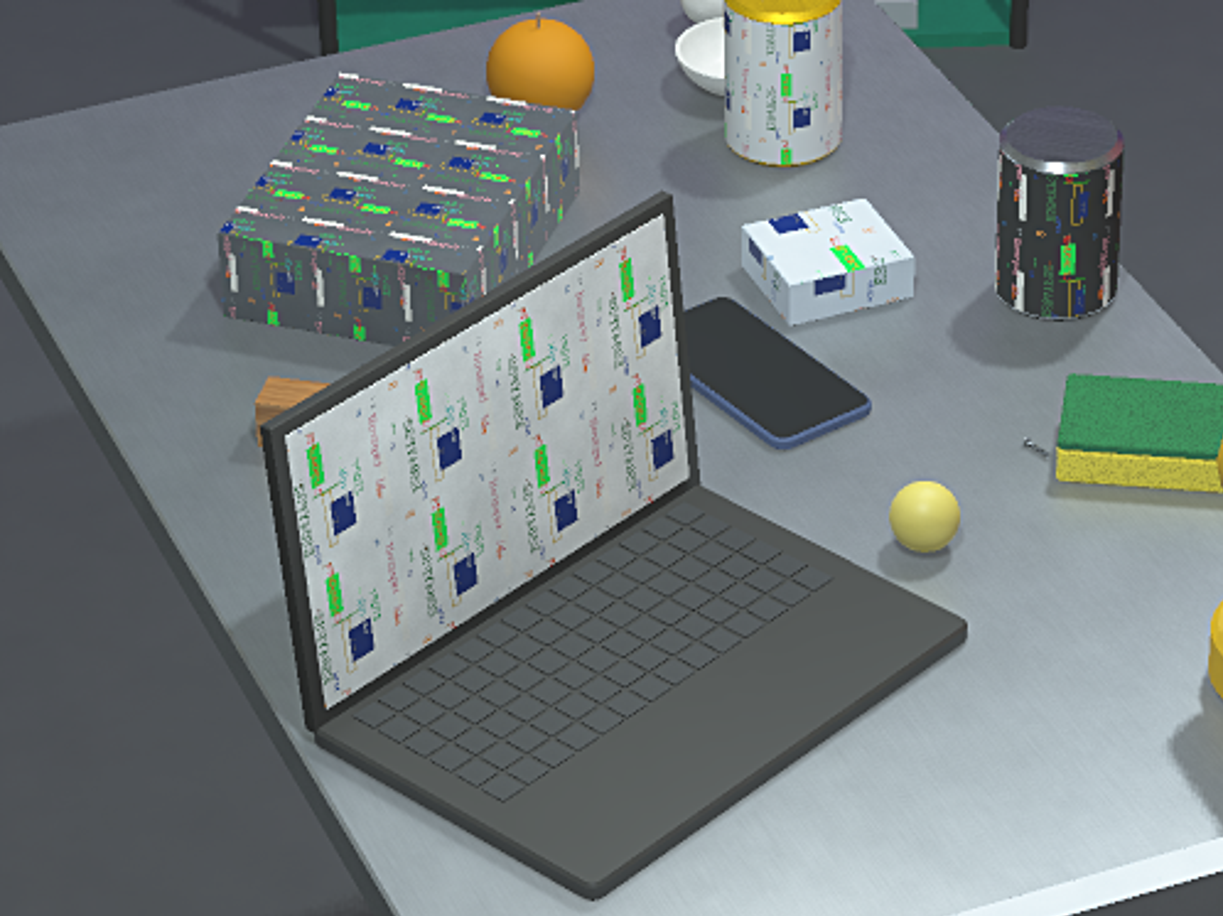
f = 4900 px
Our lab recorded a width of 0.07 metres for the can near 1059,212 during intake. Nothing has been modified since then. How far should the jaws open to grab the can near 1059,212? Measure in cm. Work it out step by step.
Real span = 7.0 cm, as given
No estimate is needed, so the answer is 7.0 cm.
